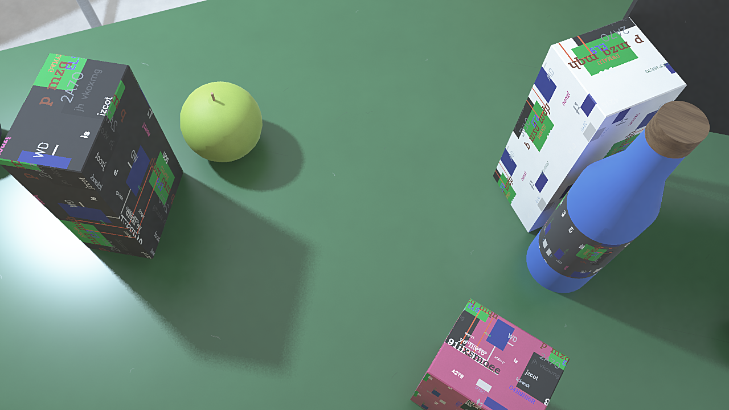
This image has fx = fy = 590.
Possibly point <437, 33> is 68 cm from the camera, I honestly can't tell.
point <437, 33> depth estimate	67.3 cm
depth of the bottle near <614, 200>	40.2 cm
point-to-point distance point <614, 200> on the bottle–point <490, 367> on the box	14.1 cm
